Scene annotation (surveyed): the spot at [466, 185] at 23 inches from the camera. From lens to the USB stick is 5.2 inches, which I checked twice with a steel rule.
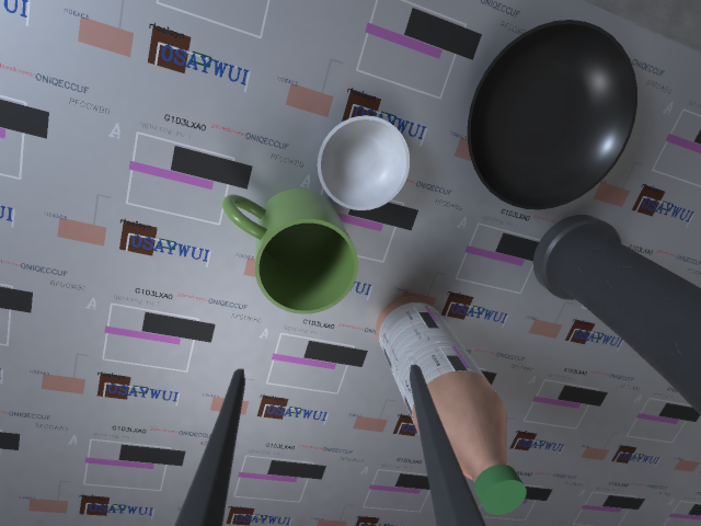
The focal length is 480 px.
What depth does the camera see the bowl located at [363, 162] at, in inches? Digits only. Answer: 21.5
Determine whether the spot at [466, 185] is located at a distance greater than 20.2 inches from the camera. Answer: Yes.
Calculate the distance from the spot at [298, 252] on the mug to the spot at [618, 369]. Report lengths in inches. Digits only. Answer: 21.1
